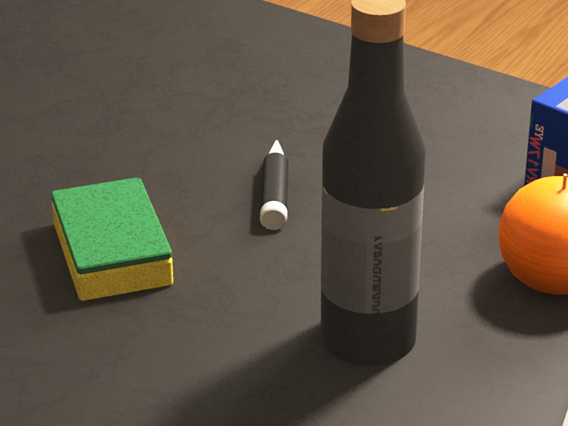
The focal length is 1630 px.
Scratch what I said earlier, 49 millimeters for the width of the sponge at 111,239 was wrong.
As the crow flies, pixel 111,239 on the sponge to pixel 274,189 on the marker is 128 millimeters.
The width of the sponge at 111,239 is 66 millimeters.
